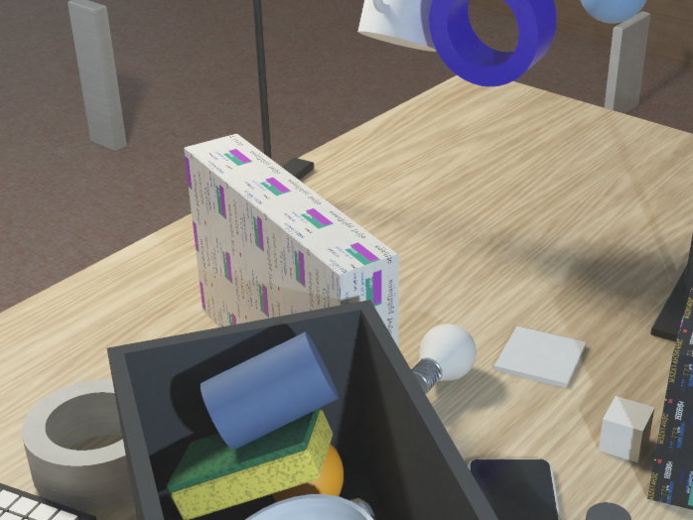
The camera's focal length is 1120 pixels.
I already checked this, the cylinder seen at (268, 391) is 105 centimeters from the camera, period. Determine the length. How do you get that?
Depth = 105.0 cm (as stated)
Edge pixels: (212, 419), (324, 363)
Size in the image = sqrt((324 - 212)^2 + (419 - 363)^2) = 125 px
Physical size = depth * size in the image / focal length = 105.0 * 125 / 1120 = 11.7 cm
